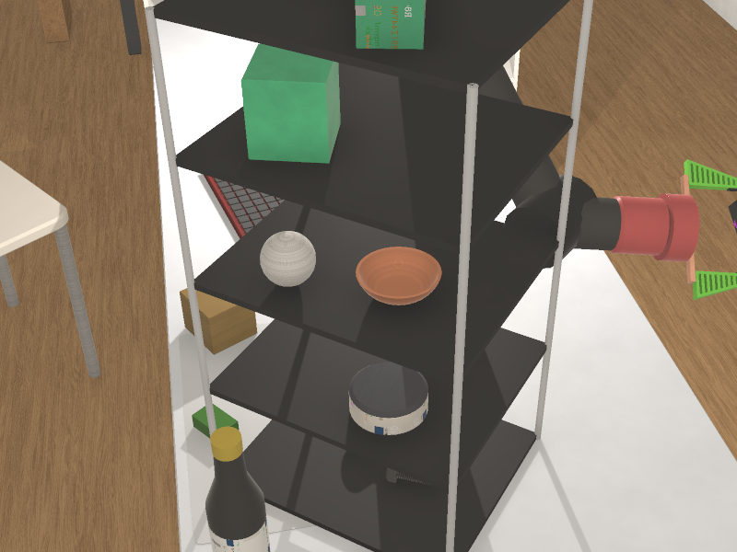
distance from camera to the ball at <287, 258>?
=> 103.1 cm
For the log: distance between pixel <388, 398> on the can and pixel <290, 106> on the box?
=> 33.6 cm
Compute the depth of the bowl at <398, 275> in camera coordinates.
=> 107.5 cm
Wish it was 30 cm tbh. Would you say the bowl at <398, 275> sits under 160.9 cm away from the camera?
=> yes
